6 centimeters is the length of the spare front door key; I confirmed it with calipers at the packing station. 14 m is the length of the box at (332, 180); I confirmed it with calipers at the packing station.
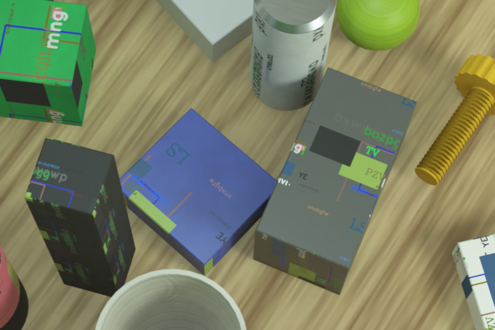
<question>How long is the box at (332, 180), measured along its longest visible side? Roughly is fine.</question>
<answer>I think there's been a mix-up: it looks like 14 centimeters, not 14 m.</answer>
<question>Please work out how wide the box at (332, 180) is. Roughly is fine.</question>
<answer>7 centimeters.</answer>
